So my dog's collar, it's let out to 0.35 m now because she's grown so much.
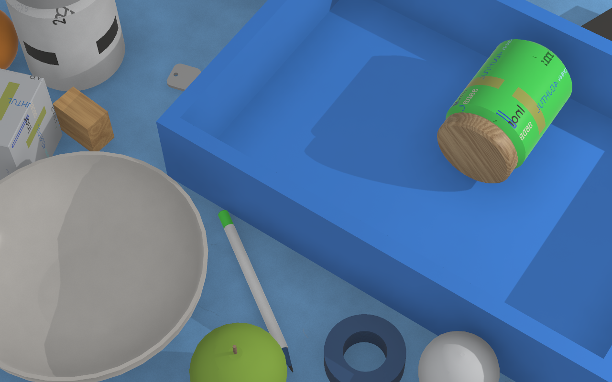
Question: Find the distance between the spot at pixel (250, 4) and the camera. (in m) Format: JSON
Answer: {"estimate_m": 1.054}

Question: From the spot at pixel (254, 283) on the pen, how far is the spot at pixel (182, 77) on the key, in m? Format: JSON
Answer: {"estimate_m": 0.213}

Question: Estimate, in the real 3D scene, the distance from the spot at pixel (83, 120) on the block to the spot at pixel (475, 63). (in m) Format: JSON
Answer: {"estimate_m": 0.333}

